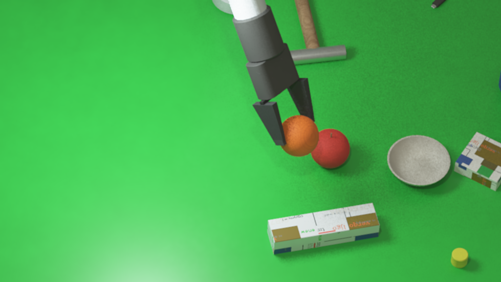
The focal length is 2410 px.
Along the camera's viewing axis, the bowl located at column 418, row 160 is 4.2 metres out.
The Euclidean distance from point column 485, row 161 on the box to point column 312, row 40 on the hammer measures 0.4 metres.
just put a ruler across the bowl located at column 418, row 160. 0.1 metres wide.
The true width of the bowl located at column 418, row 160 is 0.1 metres.
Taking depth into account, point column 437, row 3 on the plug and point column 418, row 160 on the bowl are 0.3 metres apart.
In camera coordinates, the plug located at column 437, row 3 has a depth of 4.1 metres.
